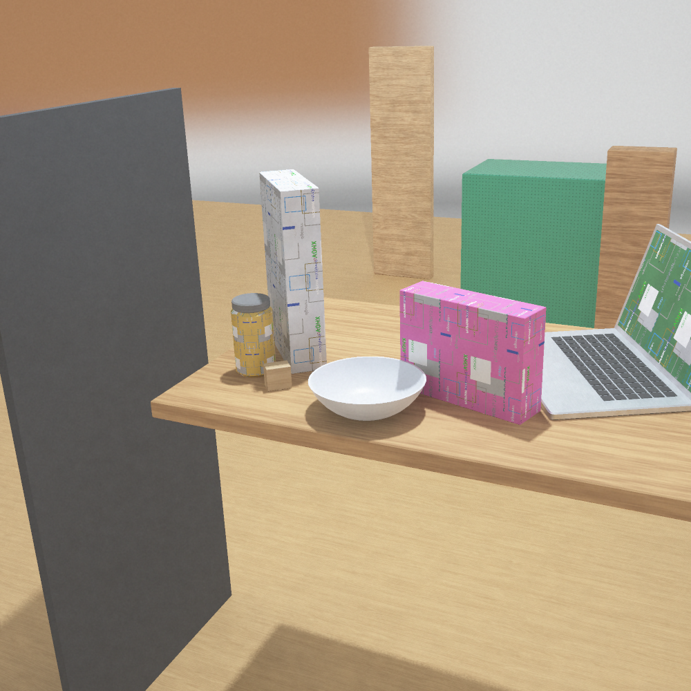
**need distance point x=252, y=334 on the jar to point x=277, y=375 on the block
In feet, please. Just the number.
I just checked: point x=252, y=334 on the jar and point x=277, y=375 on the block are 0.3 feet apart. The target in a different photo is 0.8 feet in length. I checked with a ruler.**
0.3

